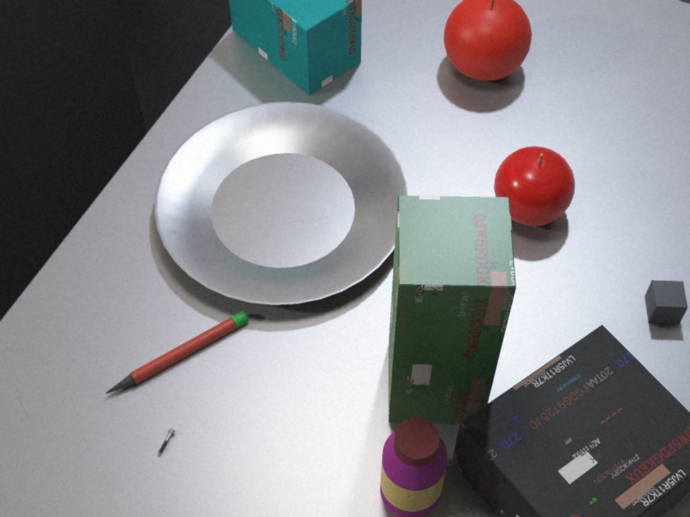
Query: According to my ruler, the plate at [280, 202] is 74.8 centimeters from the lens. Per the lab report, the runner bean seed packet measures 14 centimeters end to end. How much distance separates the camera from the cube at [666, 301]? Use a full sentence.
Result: The cube at [666, 301] sits 68.1 centimeters from the camera.
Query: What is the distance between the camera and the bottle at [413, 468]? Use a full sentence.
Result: Seen from the camera, the bottle at [413, 468] lies at a depth of 57.3 centimeters.
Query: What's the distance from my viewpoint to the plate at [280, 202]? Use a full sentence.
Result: The plate at [280, 202] has a depth from the camera of 74.8 centimeters.
